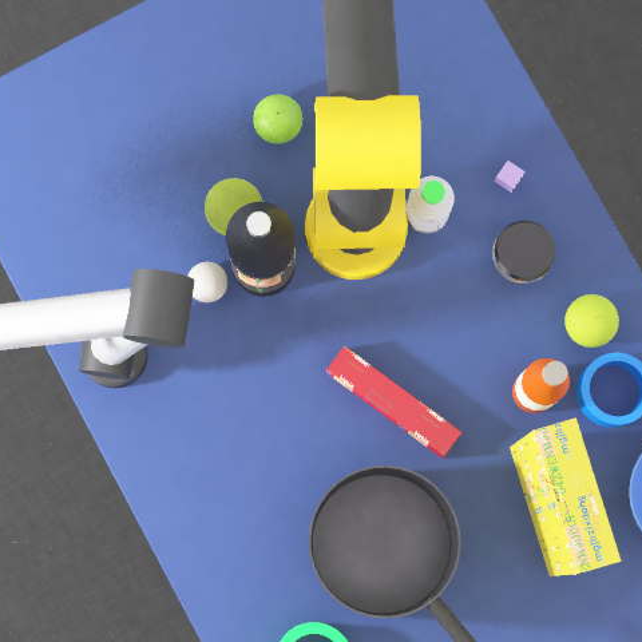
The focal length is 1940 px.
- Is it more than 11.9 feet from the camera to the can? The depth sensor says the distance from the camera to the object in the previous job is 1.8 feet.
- no
